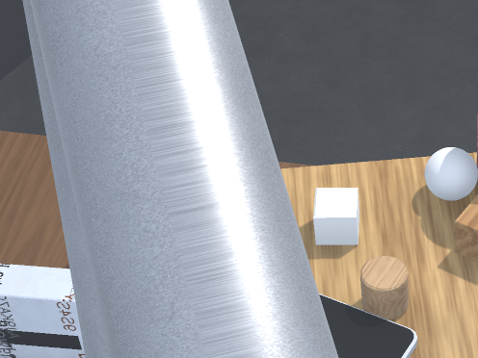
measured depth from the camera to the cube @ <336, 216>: 98.7 cm
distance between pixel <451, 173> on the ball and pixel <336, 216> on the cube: 9.1 cm
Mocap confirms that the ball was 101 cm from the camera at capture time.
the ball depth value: 101 cm
